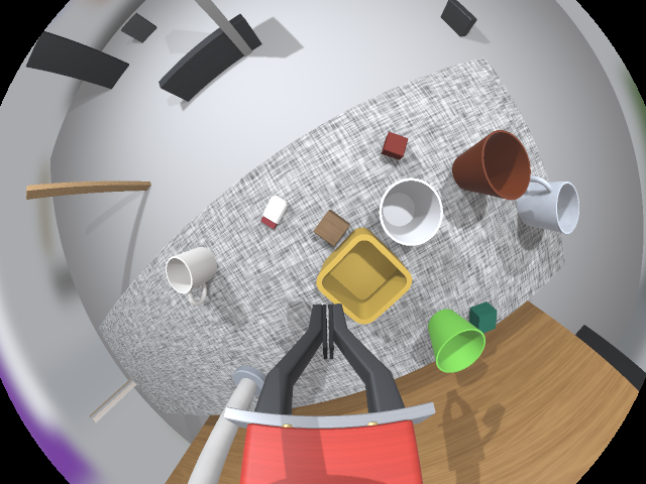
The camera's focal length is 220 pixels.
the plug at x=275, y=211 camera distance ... 34.2cm
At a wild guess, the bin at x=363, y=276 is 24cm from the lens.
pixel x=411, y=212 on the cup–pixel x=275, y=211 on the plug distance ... 21.7cm
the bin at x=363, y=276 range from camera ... 35.4cm
